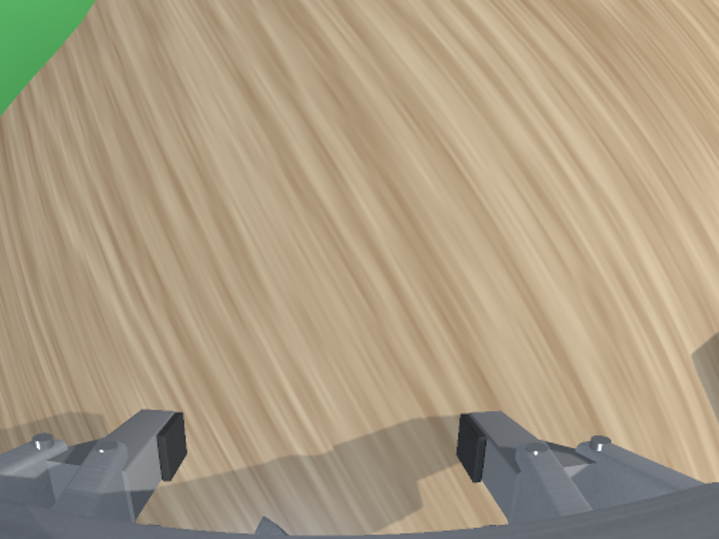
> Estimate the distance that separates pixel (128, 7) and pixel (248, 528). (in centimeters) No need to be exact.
20 centimeters
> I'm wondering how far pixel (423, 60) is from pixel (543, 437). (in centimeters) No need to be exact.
11 centimeters
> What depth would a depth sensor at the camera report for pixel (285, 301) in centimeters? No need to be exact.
13 centimeters
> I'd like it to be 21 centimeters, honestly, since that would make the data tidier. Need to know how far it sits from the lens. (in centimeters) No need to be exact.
13 centimeters
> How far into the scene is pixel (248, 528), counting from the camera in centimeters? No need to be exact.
12 centimeters
